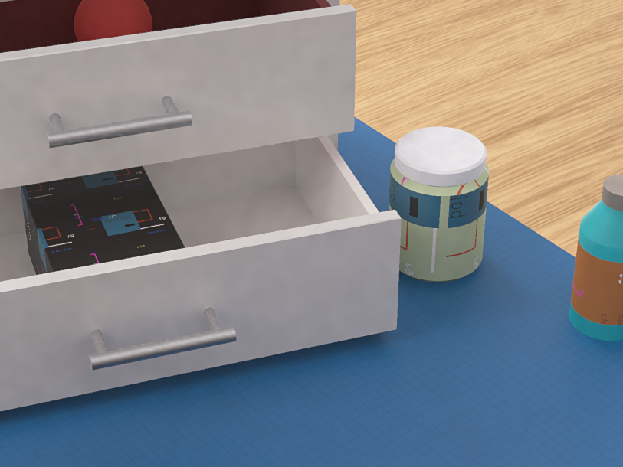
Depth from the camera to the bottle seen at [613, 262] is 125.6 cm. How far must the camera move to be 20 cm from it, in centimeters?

105.6 cm.

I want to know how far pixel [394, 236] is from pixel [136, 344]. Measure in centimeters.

About 23.2 cm.

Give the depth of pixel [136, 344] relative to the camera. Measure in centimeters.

About 120.4 cm.

